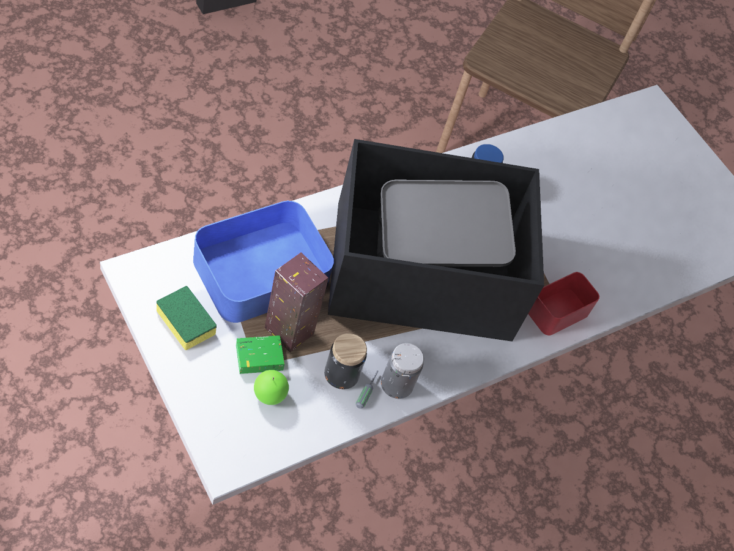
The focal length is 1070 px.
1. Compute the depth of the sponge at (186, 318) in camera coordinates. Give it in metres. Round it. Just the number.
2.1
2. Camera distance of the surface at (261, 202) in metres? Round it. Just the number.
3.4
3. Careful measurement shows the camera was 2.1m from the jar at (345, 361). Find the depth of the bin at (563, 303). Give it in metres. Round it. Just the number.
2.4
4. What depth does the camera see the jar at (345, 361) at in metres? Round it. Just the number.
2.1
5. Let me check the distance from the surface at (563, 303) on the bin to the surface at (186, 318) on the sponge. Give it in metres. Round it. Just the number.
0.8
